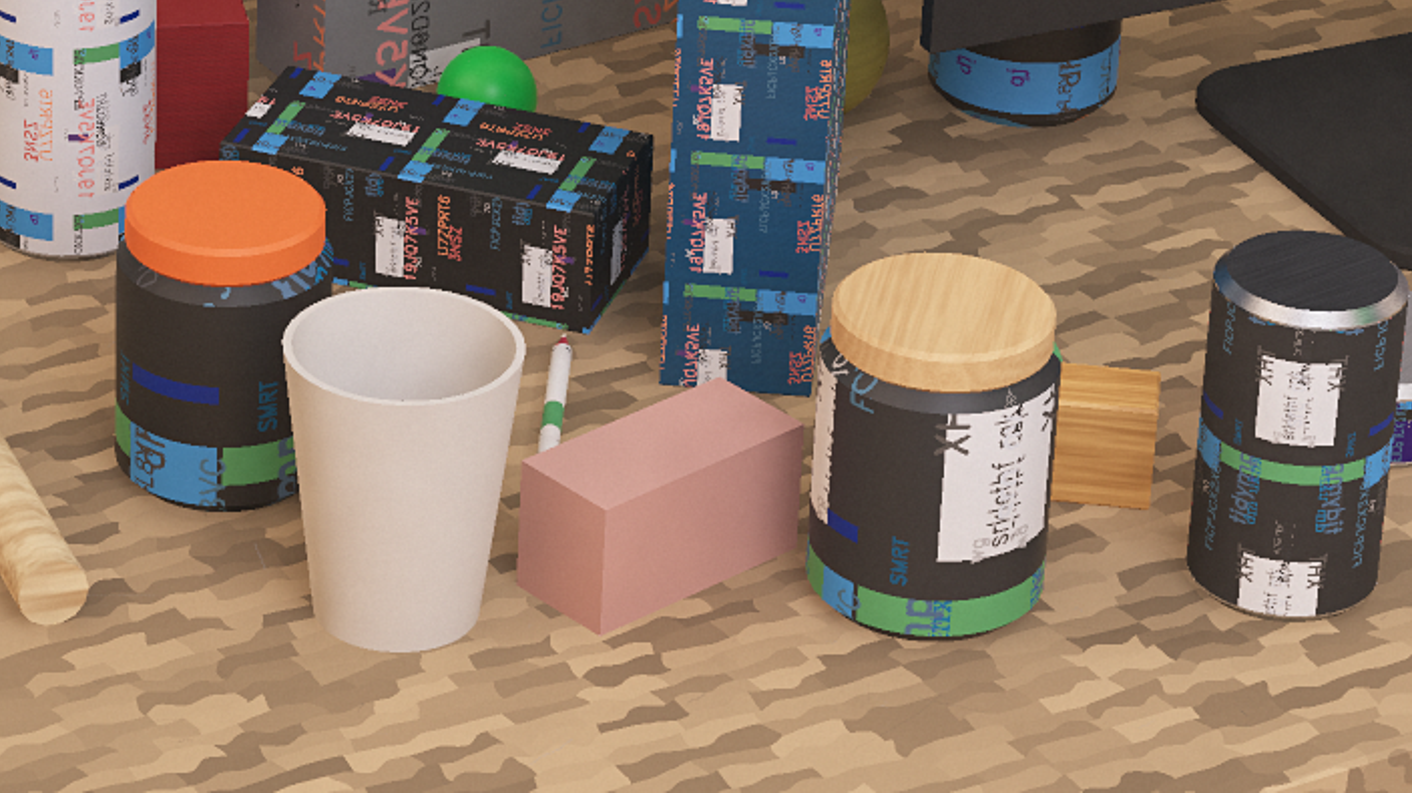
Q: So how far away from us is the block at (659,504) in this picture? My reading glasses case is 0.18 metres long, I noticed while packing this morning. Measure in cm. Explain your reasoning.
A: Physical size ≈ 10.8 cm
Edge pixels: (519, 565), (802, 445)
Size in pixels = sqrt((802 - 519)^2 + (565 - 445)^2) = 307 px
Focal length ≈ 6140 px
Depth = focal length * physical size / size in pixels = 6140 * 10.8 / 307 = 216.0 cm
